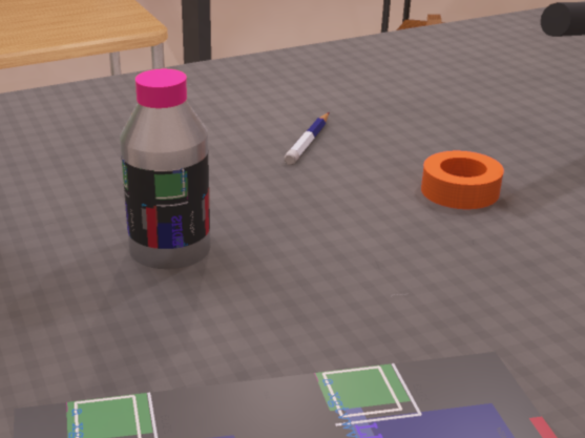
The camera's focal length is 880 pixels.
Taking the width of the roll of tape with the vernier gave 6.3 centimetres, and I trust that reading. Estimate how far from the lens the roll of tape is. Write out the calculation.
True size = 6.3 cm (as stated)
Endpoints: (422, 175), (500, 184)
Apparent size = √((500 − 422)² + (184 − 175)²) = 79 px
Depth = focal length × true size / apparent size = 880 × 6.3 / 79 = 70.2 cm
